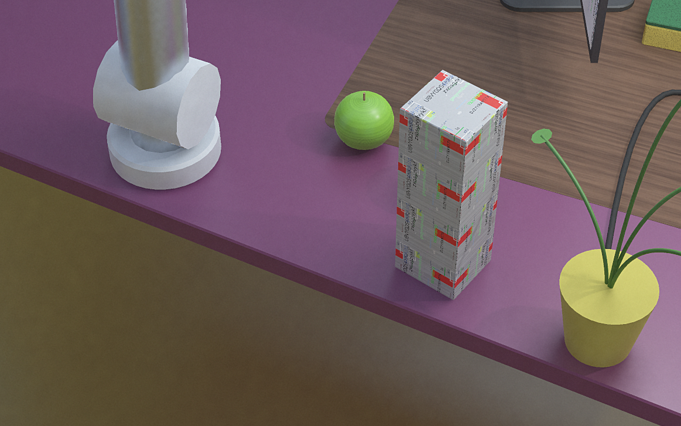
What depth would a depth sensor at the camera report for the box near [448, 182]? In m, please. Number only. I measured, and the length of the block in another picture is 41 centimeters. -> 1.3
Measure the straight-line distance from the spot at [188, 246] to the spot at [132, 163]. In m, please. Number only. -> 0.83
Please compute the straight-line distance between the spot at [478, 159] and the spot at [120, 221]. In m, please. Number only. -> 1.2
